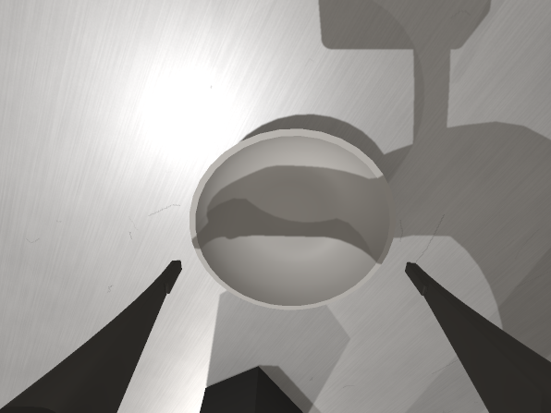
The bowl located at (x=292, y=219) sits 162mm from the camera.
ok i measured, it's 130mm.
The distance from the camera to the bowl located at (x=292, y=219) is 130mm.
